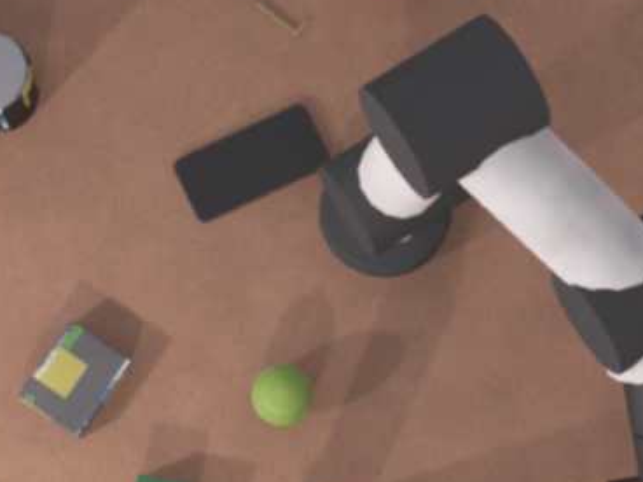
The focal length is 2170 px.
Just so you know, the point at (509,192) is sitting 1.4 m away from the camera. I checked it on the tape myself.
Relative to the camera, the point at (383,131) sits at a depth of 1.4 m.
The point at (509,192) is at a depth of 1.4 m.
